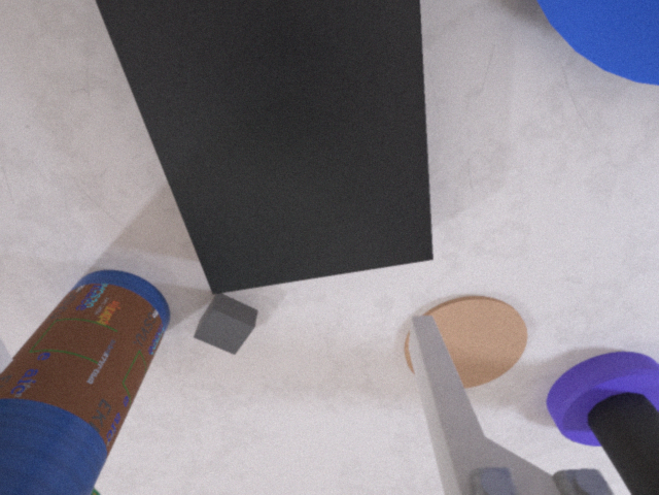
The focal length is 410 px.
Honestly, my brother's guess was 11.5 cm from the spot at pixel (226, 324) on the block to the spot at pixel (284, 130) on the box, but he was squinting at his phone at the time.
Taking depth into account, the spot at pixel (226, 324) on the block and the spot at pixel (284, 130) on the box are 13.6 cm apart.
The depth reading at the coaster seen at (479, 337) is 29.5 cm.
